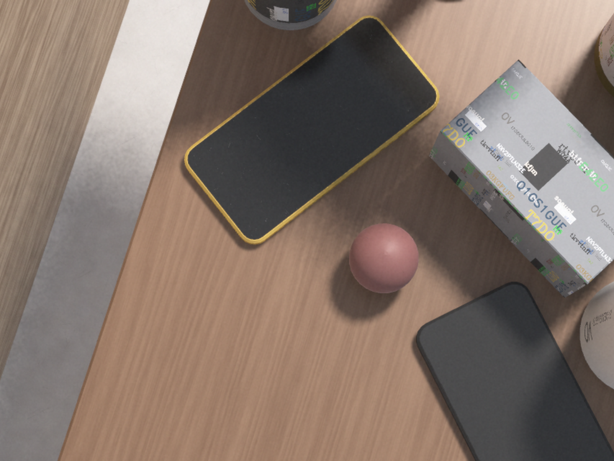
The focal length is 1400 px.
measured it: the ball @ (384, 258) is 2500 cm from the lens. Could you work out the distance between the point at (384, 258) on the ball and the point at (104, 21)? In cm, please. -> Roughly 96.9 cm in a straight line.
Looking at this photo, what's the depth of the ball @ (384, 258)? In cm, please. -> About 84 cm, going by the photo. Is 2500 cm a typo?
